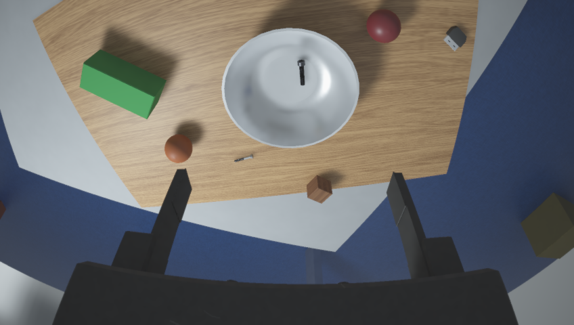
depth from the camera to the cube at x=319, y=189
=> About 45.5 cm
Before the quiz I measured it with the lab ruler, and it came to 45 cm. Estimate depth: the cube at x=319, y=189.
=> 45 cm
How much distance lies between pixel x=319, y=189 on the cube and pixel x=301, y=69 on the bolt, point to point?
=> About 19.5 cm
